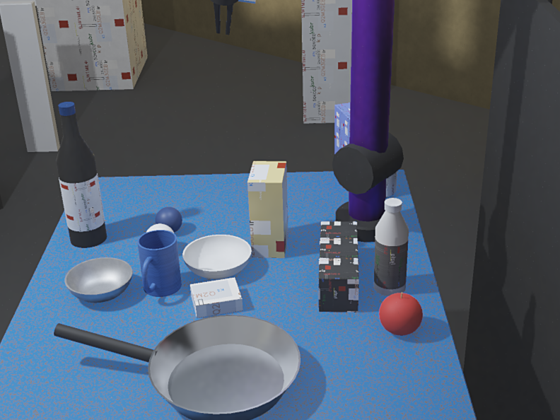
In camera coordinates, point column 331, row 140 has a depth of 3.7 metres.
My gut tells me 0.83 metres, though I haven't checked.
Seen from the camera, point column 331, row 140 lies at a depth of 3.7 metres.
